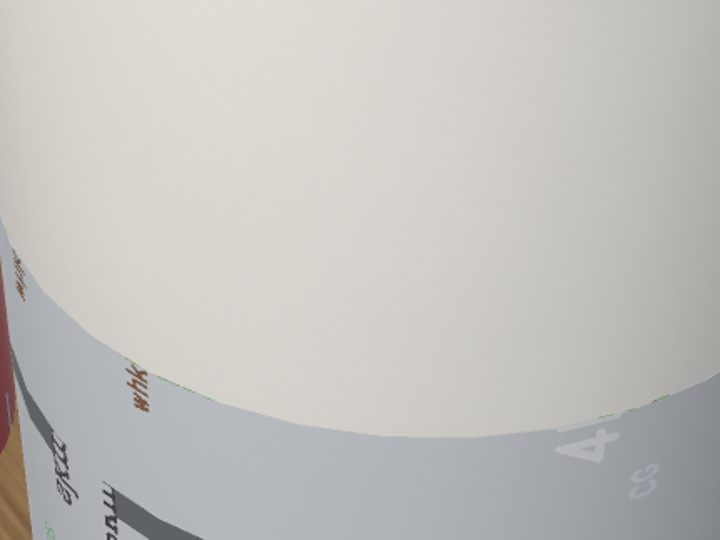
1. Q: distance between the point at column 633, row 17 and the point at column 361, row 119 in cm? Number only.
2
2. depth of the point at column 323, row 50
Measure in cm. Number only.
16
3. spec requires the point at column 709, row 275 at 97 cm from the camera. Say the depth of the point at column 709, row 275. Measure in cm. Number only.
18
